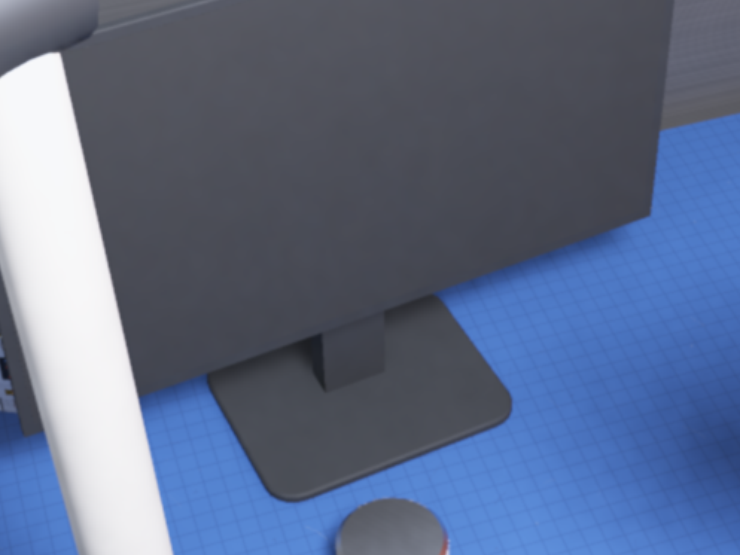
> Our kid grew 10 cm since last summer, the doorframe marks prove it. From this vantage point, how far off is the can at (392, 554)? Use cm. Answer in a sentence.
The can at (392, 554) has a depth from the camera of 133.5 cm.
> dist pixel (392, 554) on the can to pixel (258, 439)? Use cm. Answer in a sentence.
Taking depth into account, pixel (392, 554) on the can and pixel (258, 439) are 17.5 cm apart.
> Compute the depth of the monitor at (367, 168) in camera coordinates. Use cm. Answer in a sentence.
The monitor at (367, 168) sits 132.9 cm from the camera.
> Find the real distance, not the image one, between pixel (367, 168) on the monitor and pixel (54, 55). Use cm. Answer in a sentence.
The vector from pixel (367, 168) on the monitor to pixel (54, 55) has a length of 50.1 cm.
